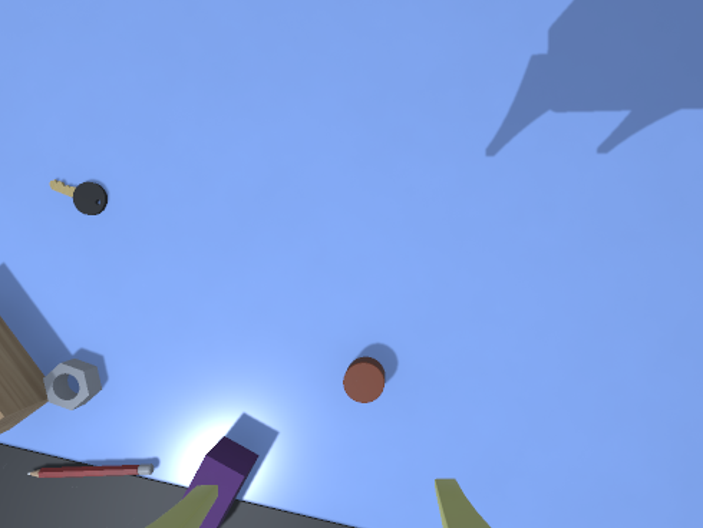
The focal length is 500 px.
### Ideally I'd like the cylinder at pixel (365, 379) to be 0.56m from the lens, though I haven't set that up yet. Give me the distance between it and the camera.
Approximately 0.354m.

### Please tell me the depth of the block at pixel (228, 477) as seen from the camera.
Somewhere near 0.347m.

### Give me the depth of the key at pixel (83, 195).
It's 0.389m away.

